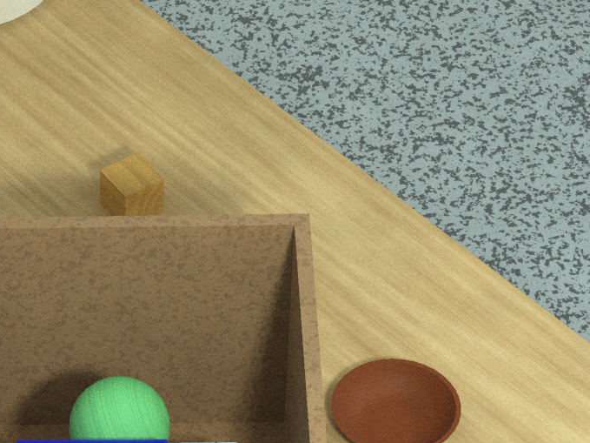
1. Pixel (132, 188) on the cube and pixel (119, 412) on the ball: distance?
0.29 meters
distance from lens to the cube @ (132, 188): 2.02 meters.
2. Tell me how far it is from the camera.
The camera is 2.02 meters from the cube @ (132, 188).
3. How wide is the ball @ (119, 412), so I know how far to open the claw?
0.05 meters
